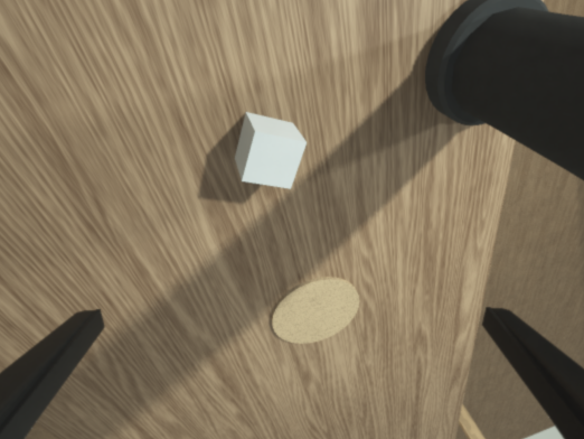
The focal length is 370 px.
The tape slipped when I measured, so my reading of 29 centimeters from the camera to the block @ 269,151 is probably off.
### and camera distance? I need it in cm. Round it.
~24 centimeters

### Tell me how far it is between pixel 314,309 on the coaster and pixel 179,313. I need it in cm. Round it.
~14 centimeters

